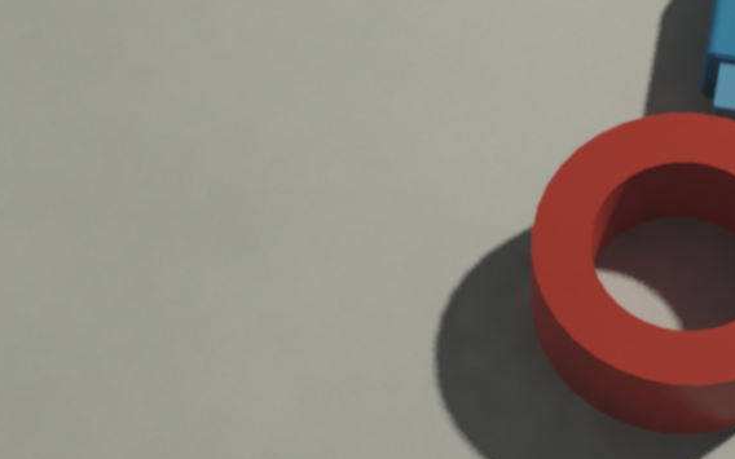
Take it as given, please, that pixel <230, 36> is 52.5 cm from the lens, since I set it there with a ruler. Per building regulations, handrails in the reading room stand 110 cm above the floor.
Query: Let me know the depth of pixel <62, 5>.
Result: ~53.1 cm.
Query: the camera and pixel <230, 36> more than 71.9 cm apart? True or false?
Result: False.
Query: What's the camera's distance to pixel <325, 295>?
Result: ~49.3 cm.
